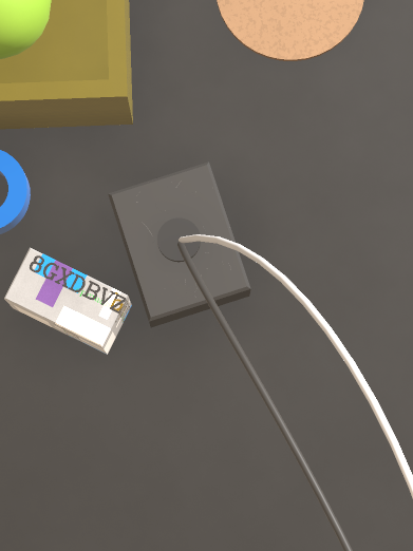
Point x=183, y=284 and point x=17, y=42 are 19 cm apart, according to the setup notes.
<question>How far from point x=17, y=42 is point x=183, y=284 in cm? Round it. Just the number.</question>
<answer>19</answer>
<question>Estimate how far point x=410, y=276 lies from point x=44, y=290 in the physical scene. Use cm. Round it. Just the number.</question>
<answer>25</answer>
